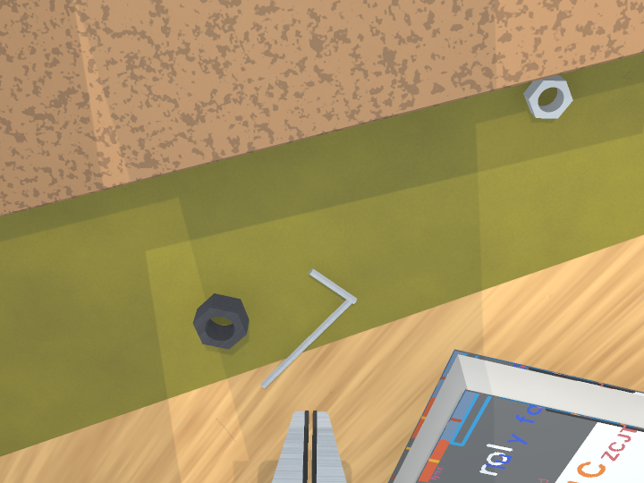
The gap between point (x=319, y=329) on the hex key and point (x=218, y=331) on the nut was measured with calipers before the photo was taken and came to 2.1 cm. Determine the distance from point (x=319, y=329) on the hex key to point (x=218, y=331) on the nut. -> 2.1 cm
